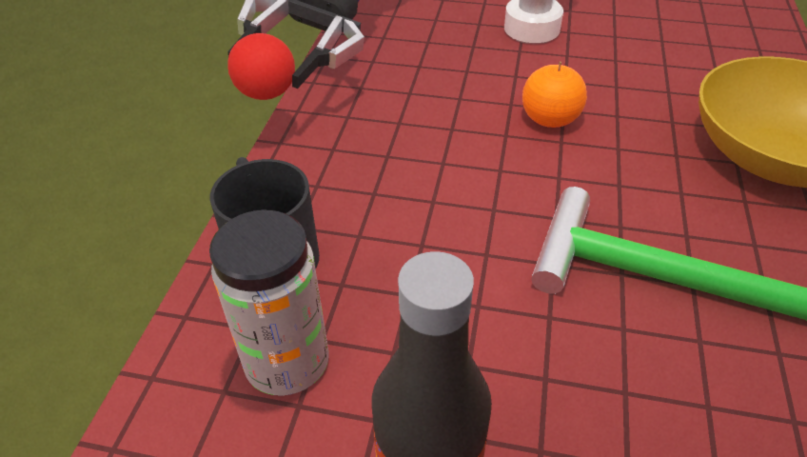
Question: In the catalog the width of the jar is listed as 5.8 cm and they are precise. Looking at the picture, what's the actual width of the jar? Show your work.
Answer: Physical size = 5.8 cm (given)
No estimate is needed, so the answer is 5.8 cm.
